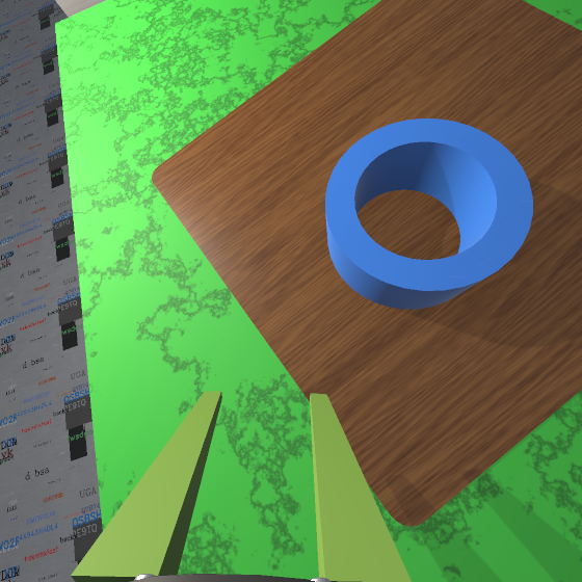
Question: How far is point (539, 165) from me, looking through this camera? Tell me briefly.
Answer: Estimated at 20.4 cm.

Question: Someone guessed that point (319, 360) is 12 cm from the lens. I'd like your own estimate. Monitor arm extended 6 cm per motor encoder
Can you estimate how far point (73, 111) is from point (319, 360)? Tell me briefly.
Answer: 36.3 cm

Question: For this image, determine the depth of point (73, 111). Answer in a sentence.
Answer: I'd say 30.1 cm.

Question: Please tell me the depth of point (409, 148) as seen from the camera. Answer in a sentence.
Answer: It's about 17.5 cm away.

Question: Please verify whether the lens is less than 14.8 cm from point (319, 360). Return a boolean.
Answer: False

